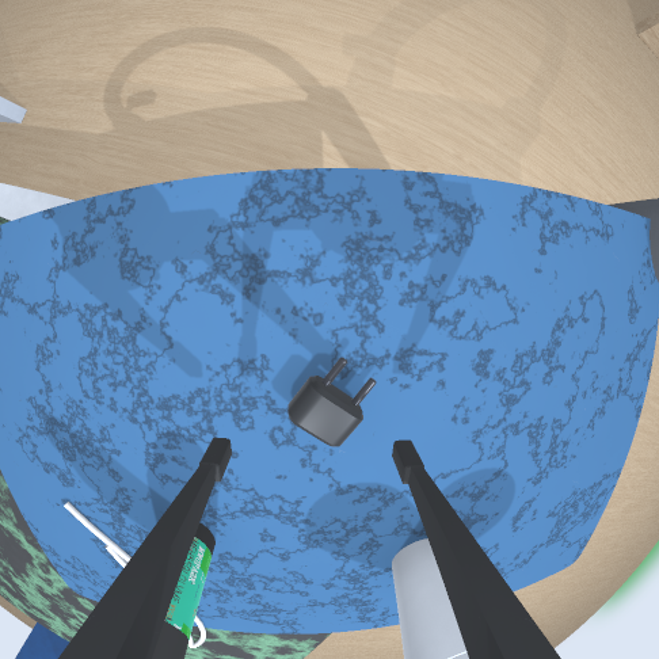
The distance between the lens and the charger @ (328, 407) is 15.1 centimeters.
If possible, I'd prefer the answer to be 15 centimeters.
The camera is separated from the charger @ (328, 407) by 15.1 centimeters.
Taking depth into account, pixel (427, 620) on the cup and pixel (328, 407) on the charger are 15.1 centimeters apart.
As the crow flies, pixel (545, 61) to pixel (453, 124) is 66.7 centimeters.
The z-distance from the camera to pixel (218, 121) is 77.2 centimeters.
